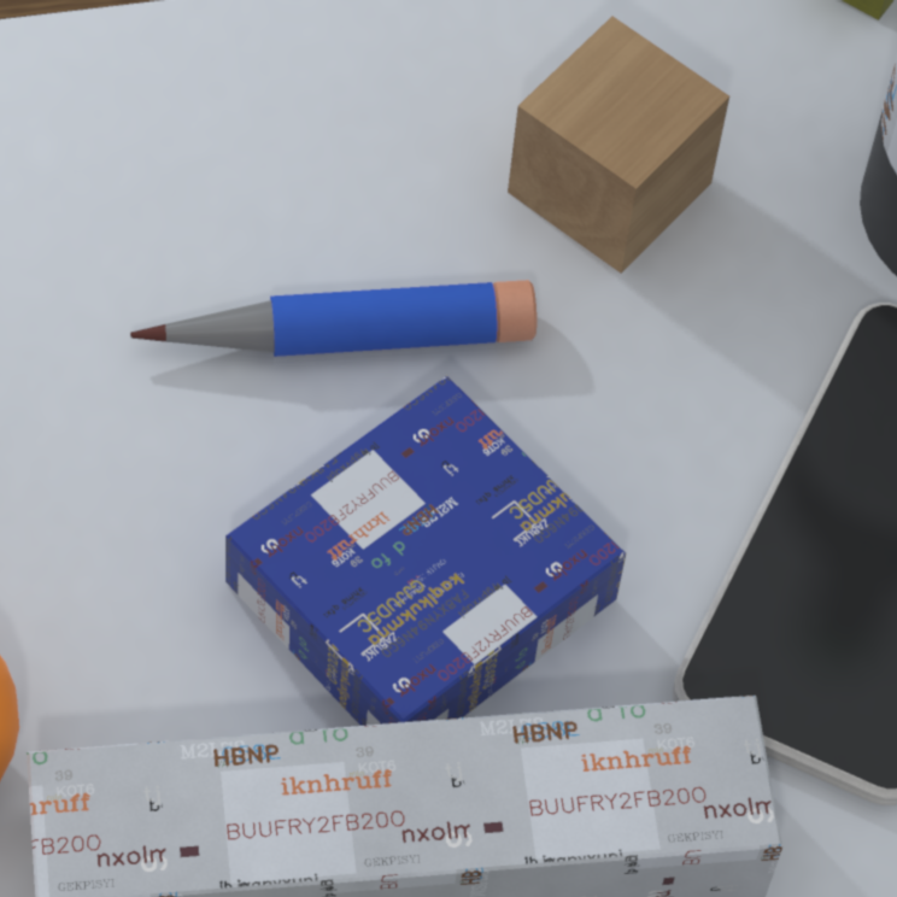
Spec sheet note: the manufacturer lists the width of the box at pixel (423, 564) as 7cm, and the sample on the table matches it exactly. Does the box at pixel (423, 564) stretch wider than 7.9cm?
no

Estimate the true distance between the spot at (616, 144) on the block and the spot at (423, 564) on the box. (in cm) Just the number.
11.7

